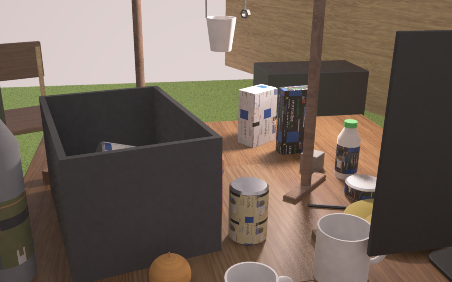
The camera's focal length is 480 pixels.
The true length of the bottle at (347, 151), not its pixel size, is 148 millimetres.
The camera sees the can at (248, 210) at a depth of 868 millimetres.
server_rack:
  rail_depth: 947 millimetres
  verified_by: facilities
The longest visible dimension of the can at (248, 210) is 126 millimetres.
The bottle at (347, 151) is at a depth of 1150 millimetres.
